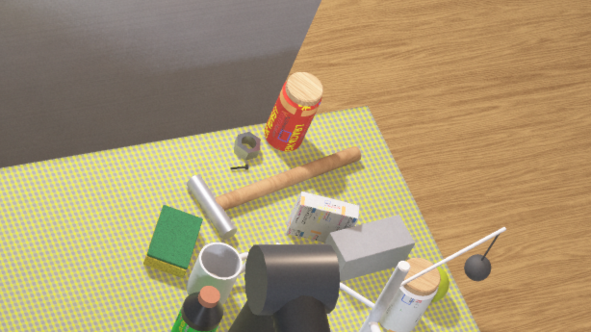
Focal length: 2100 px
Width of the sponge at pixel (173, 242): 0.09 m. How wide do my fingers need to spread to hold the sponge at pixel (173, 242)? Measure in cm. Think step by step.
True size = 9.0 cm, as given
There's nothing to calculate: the width is 9.0 cm.
